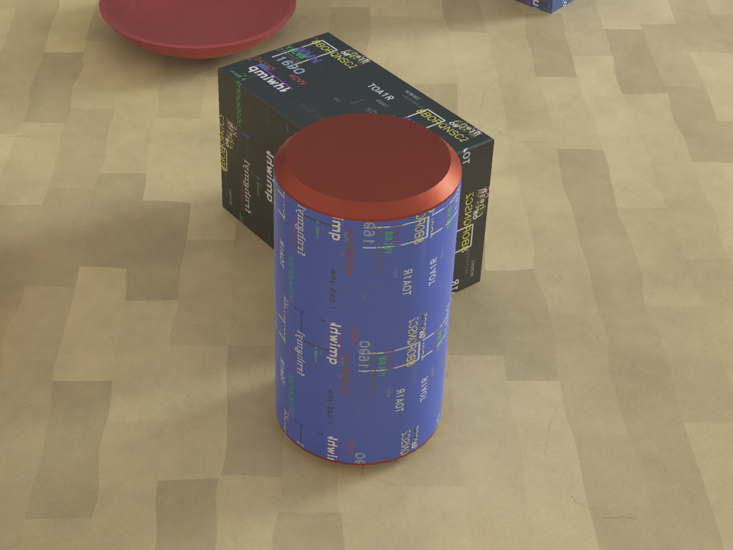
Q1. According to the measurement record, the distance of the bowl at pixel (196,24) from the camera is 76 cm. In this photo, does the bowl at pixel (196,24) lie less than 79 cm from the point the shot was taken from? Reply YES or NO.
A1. YES

